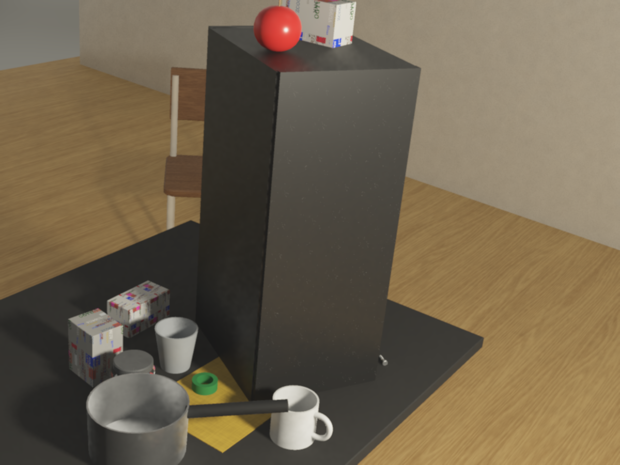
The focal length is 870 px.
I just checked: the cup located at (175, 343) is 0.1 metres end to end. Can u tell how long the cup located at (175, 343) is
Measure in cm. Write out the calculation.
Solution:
Physical span ≈ 10.0 cm (given)
So the length is 10.0 cm.
